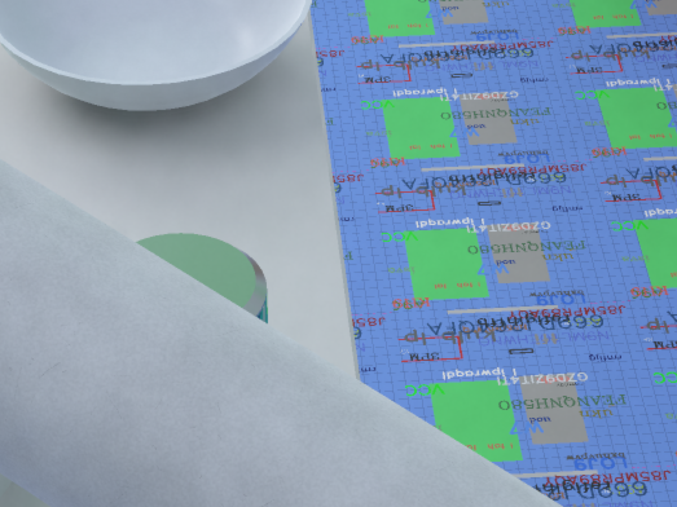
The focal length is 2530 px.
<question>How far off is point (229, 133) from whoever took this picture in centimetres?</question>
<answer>121.6 cm</answer>
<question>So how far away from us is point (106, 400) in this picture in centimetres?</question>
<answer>59.1 cm</answer>
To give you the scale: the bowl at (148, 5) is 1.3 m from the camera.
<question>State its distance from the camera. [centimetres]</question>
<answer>130 cm</answer>
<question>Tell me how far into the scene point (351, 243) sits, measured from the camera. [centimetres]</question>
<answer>255 cm</answer>
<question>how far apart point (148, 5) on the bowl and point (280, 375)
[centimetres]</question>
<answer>72.4 cm</answer>
